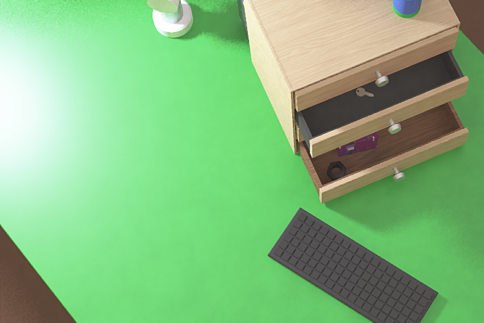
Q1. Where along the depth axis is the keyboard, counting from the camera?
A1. around 2.4 meters

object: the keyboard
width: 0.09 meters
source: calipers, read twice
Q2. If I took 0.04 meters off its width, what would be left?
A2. 0.05 meters

